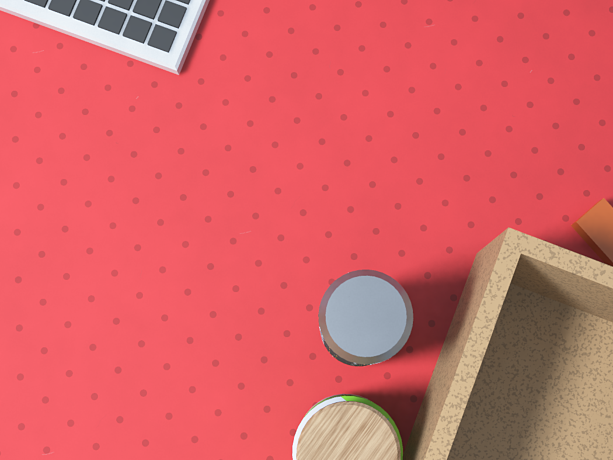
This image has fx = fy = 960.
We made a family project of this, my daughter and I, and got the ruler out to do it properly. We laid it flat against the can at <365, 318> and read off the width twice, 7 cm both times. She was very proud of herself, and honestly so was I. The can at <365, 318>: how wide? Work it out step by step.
Actual span ≈ 7.0 cm (your figure)
There's nothing to calculate: the width is 7.0 cm.
